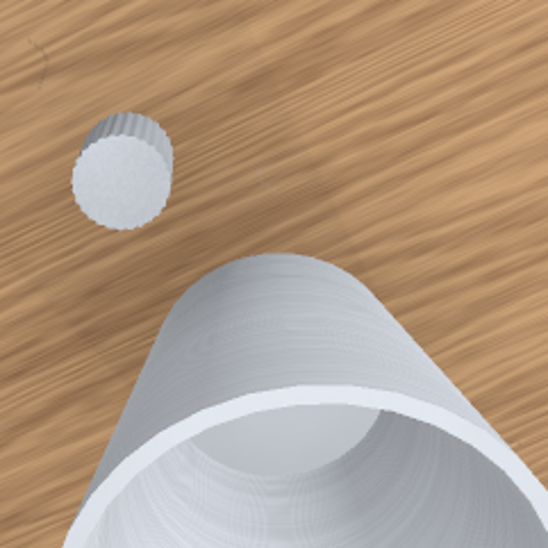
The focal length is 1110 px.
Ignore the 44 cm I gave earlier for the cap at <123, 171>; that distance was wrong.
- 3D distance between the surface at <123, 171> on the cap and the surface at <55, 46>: 3 cm
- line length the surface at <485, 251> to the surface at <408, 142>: 3 cm
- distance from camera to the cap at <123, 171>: 22 cm
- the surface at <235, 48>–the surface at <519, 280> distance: 9 cm
